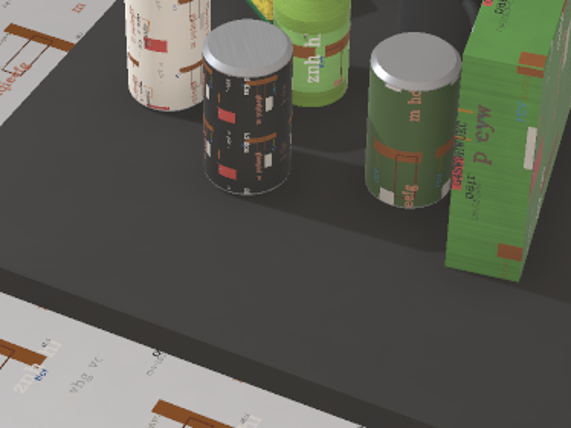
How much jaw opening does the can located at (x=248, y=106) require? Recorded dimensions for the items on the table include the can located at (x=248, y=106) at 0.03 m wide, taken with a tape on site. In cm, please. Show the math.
True size = 3.0 cm (from the question)
Answer: 3.0 cm
